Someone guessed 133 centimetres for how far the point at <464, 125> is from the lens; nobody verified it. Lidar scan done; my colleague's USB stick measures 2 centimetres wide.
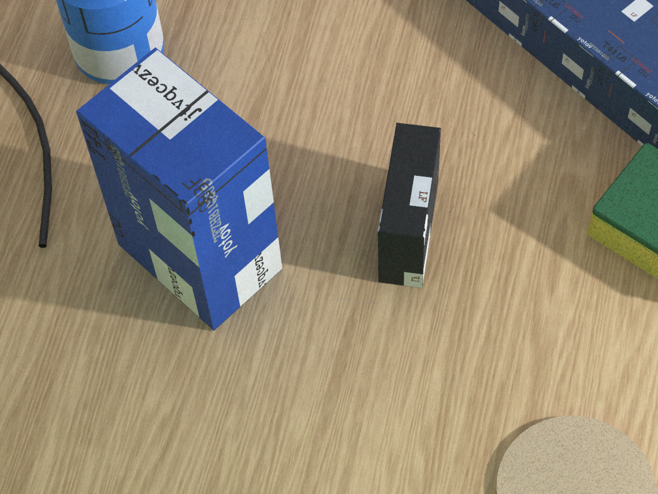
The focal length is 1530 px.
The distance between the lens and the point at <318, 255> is 101 centimetres.
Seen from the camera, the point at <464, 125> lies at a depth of 105 centimetres.
